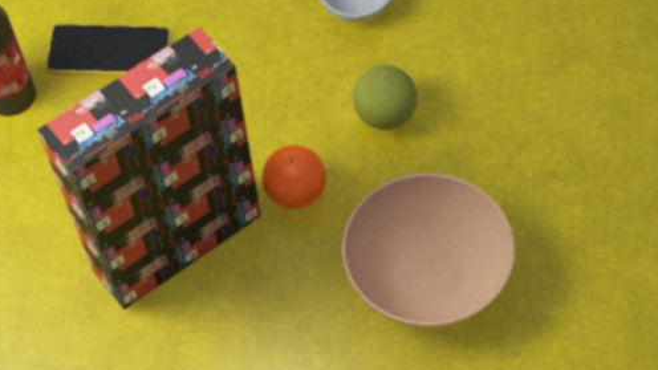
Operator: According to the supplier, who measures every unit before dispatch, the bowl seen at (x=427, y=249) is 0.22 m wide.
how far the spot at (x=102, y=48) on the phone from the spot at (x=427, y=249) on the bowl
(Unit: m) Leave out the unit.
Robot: 0.55
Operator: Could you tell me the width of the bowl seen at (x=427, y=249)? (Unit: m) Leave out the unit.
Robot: 0.22
